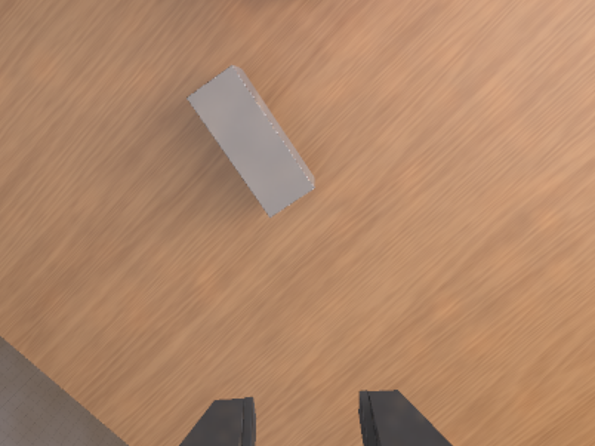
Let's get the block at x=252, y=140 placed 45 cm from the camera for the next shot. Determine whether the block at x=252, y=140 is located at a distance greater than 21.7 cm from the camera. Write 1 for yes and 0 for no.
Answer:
1
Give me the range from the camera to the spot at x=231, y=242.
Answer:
I'd estimate 40.7 cm.
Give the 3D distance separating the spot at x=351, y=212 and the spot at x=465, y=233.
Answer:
Close to 8.3 cm.
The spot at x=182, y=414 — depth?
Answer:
43.8 cm, roughly.
